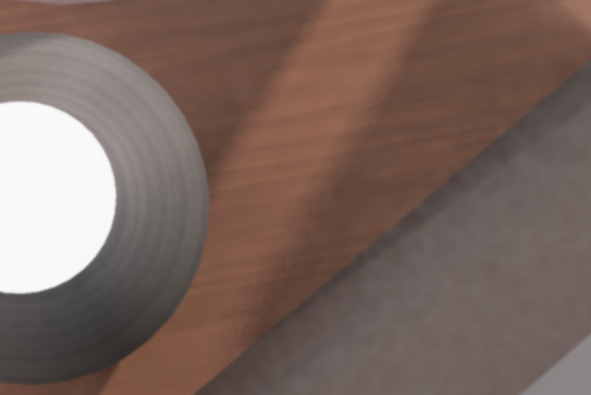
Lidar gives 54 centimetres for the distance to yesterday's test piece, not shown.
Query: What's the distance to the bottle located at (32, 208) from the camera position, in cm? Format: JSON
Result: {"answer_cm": 24}
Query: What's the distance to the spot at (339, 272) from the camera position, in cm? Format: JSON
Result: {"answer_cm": 38}
